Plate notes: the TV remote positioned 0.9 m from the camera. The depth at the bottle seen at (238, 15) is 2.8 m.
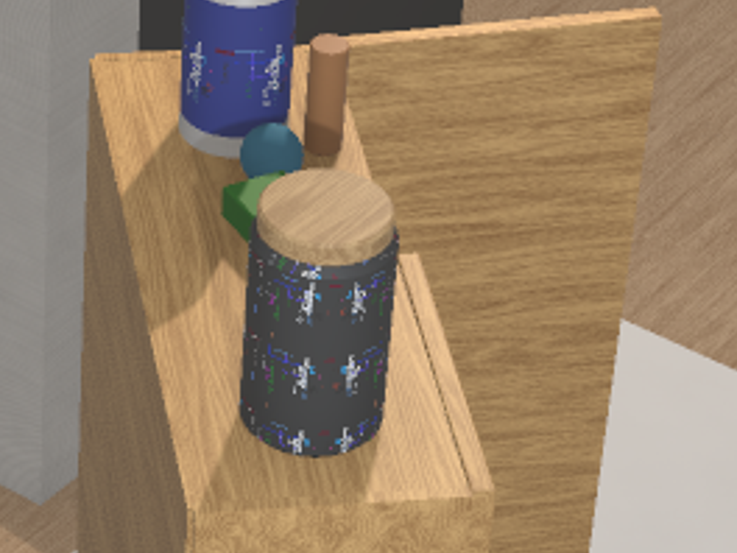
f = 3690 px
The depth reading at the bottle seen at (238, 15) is 2.8 m.
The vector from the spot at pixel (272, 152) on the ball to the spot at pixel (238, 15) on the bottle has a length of 0.1 m.
